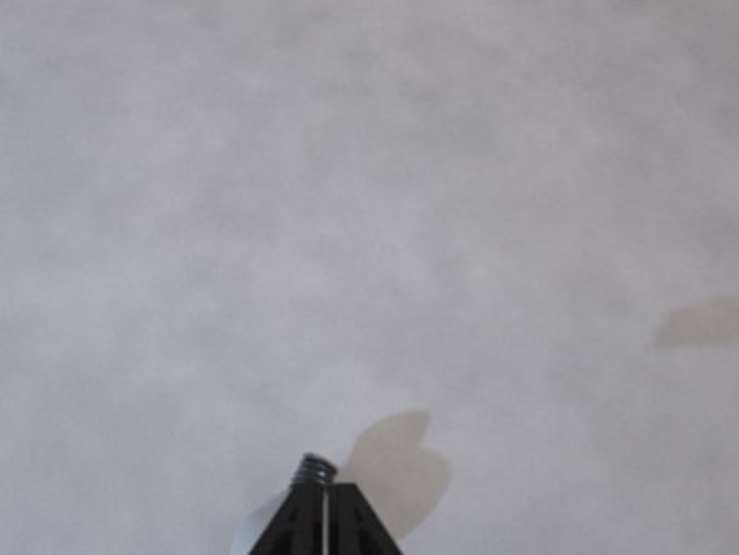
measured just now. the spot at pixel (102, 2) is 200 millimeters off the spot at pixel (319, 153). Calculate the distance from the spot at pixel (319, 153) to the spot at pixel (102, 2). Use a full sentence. The 3D distance between the spot at pixel (319, 153) and the spot at pixel (102, 2) comes to 200 millimeters.
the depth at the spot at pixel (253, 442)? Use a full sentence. The spot at pixel (253, 442) is at a depth of 259 millimeters.
